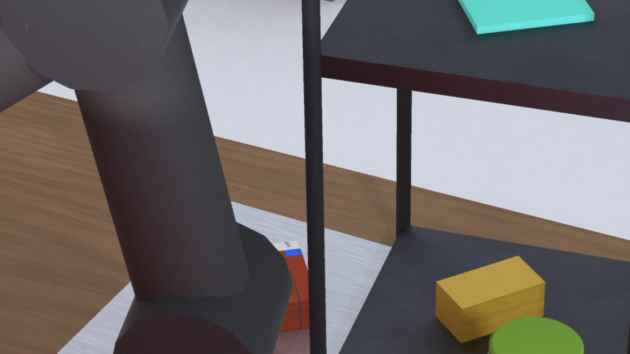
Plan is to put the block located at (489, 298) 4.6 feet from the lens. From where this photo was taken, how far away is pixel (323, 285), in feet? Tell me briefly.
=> I'd say 4.9 feet.
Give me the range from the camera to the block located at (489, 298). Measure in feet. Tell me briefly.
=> The depth is 5.2 feet.
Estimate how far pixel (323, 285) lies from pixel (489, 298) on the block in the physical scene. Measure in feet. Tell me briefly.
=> 0.6 feet
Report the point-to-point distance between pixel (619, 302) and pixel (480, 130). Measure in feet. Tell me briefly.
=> About 5 feet, straight-line.
